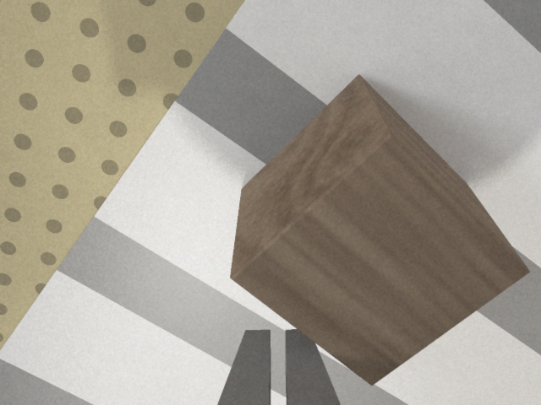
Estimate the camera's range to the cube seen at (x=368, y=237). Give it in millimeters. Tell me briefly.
Estimated at 98 mm.
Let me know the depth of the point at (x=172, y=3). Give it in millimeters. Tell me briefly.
It's roughly 119 mm from the lens.
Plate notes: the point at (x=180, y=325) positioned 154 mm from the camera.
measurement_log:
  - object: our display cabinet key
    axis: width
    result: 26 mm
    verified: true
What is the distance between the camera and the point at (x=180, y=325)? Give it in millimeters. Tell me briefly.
Depth: 154 mm.
